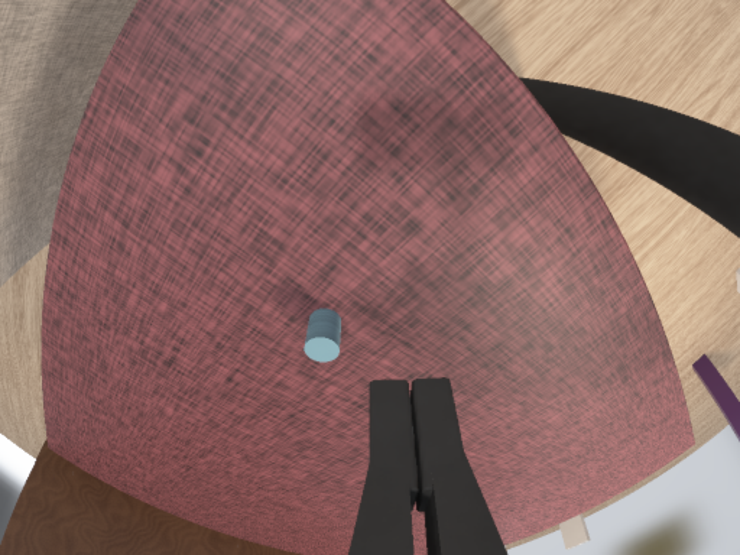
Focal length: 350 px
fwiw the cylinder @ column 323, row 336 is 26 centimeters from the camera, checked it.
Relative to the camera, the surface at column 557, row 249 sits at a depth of 25.9 centimeters.
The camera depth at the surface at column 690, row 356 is 174.8 centimeters.
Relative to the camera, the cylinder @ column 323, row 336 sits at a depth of 26 centimeters.
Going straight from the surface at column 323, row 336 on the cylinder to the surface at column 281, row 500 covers 47.5 centimeters.
